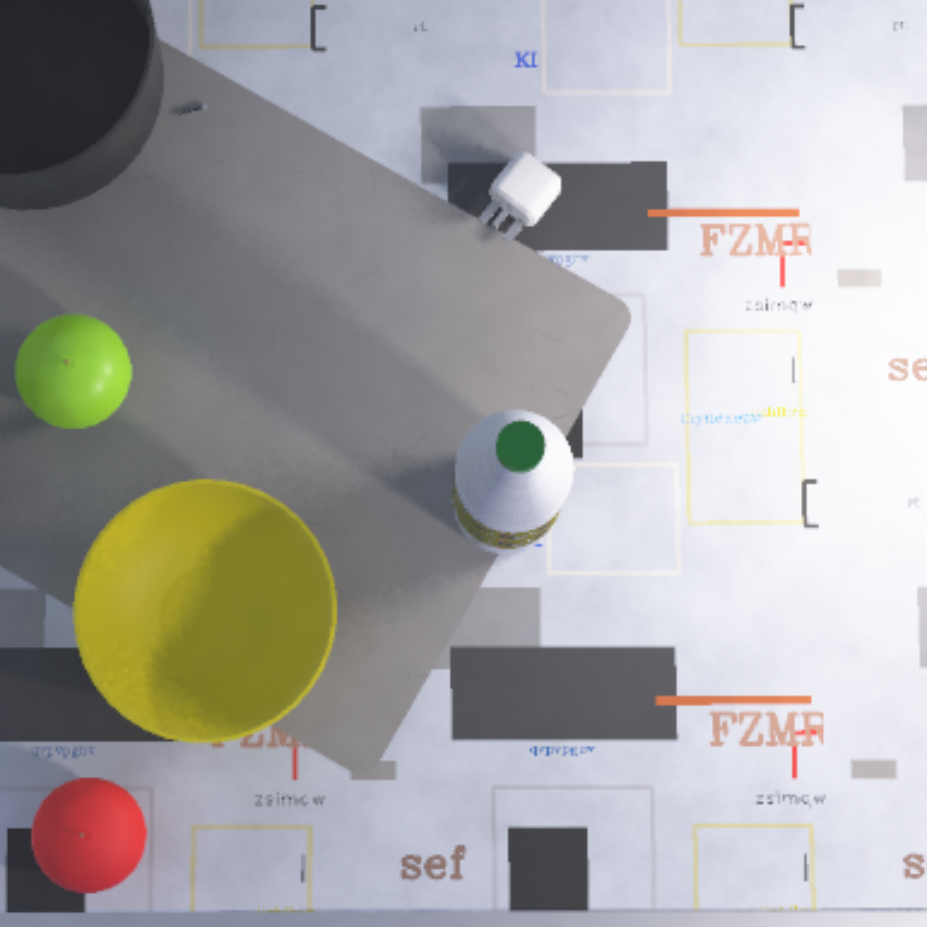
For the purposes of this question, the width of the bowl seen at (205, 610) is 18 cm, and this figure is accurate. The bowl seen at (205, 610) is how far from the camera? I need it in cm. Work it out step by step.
True size ≈ 18.0 cm (given)
Opposite edges: (75, 611), (335, 611)
Apparent size = 335 - 75 = 260 px
Focal length ≈ 2870 px
Depth = focal length * true size / apparent size = 2870 * 18.0 / 260 = 198.7 cm
